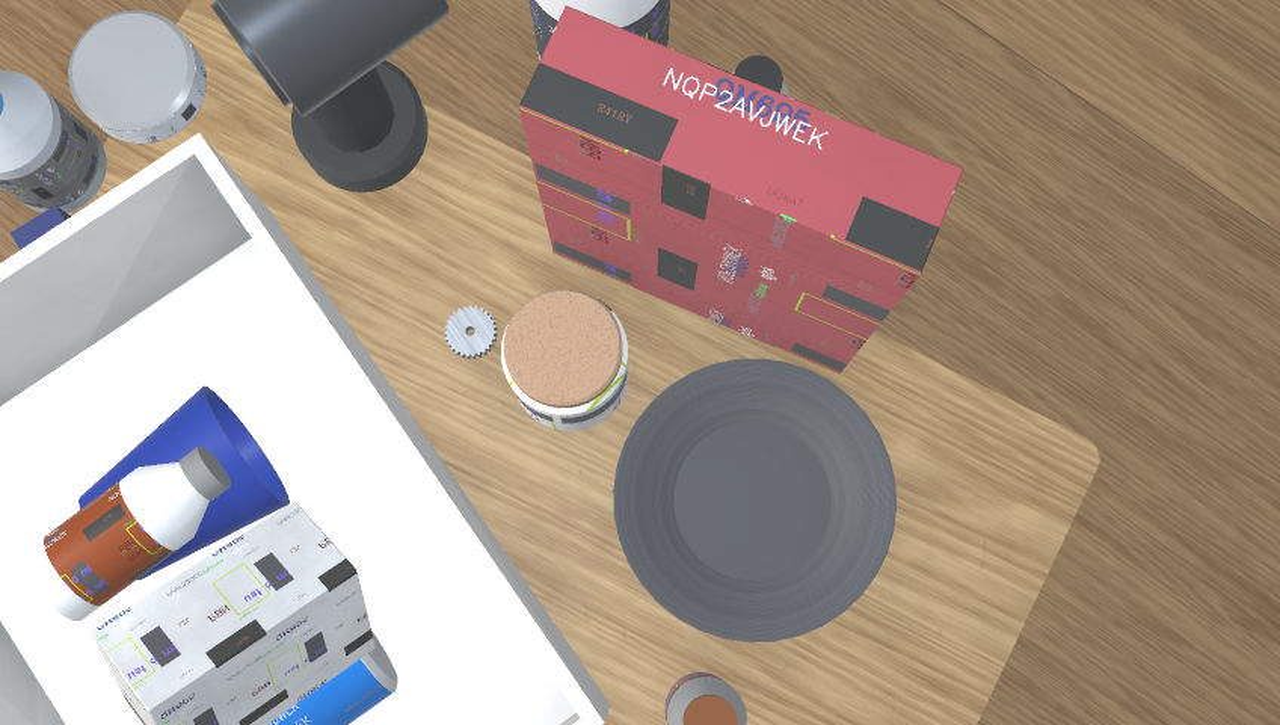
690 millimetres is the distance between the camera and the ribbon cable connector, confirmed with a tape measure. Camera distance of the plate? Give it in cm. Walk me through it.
Real size ≈ 18.1 cm
Endpoints: (613, 499), (895, 499)
Size in pixels = 895 - 613 = 282 px
Focal length ≈ 1510 px
Depth = focal length × real size / size in pixels = 1510 × 18.1 / 282 = 96.9 cm
